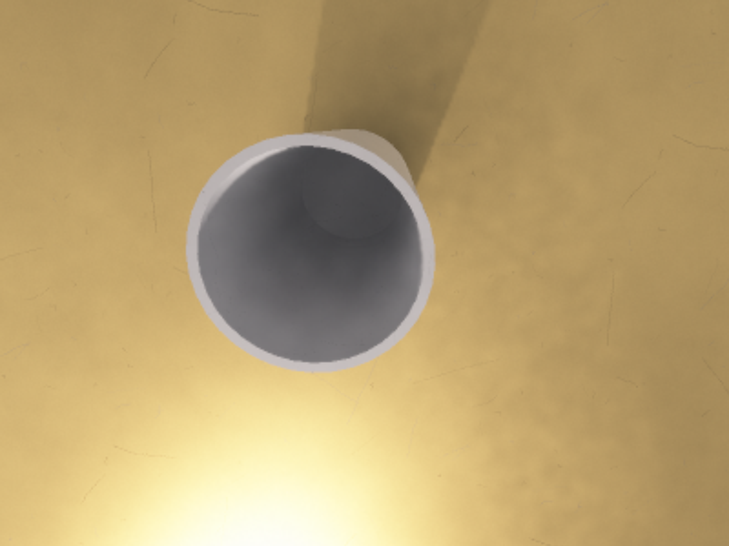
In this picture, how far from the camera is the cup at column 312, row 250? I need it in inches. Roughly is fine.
11
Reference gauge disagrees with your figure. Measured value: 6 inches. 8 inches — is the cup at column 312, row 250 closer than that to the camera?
Yes.
